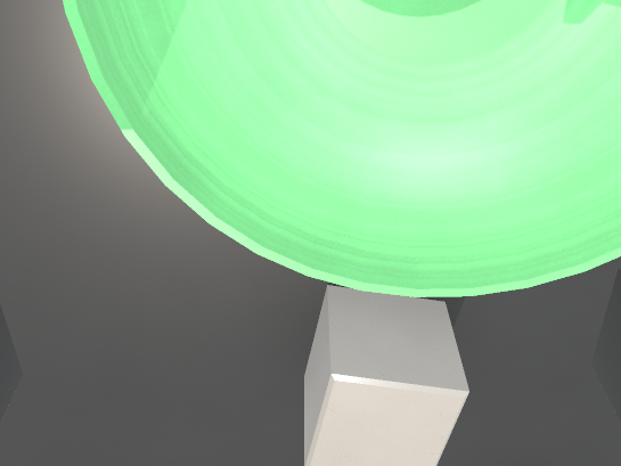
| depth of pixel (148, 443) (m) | 0.31 |
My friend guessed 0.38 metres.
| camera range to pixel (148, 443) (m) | 0.31 |
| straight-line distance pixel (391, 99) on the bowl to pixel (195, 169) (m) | 0.07 |
